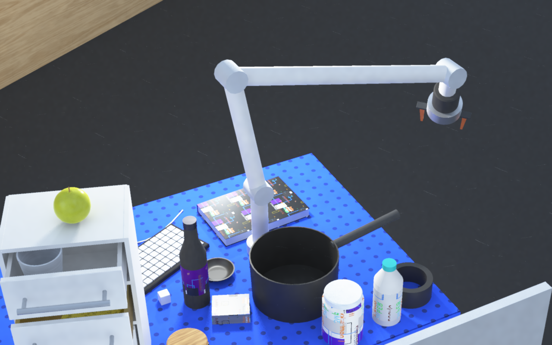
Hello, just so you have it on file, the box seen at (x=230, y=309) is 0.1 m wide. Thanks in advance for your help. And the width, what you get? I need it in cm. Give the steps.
Actual size ≈ 10.0 cm, as given
So the width is 10.0 cm.
